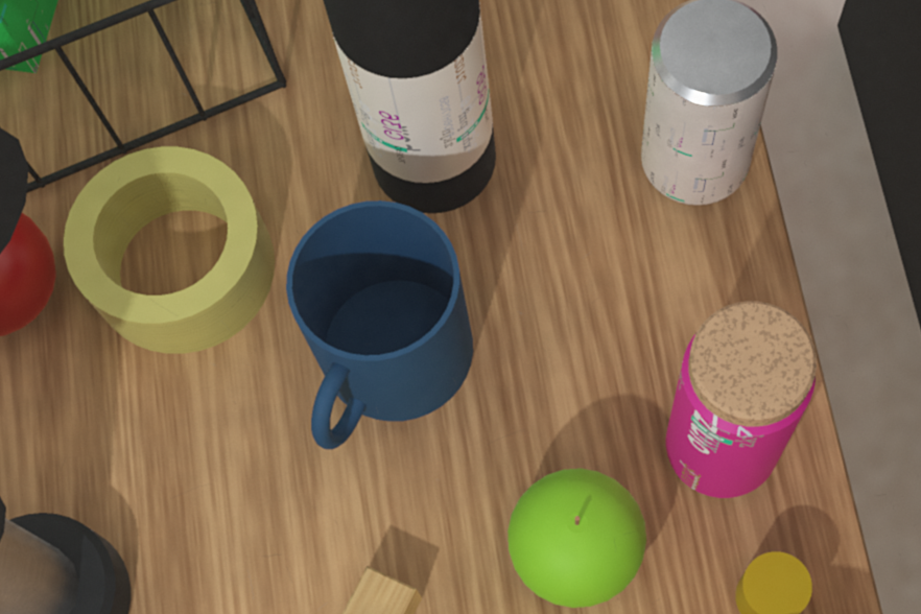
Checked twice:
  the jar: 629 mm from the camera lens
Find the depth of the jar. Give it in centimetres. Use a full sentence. The z-distance from the camera to the jar is 62.9 cm.
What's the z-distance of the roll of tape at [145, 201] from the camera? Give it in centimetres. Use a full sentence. Seen from the camera, the roll of tape at [145, 201] lies at a depth of 79.9 cm.
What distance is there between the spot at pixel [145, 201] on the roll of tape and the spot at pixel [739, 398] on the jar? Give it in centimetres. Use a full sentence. Measured point to point, the spot at pixel [145, 201] on the roll of tape and the spot at pixel [739, 398] on the jar are 38.6 cm apart.
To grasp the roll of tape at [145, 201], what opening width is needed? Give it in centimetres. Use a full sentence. The width of the roll of tape at [145, 201] is 10.6 cm.
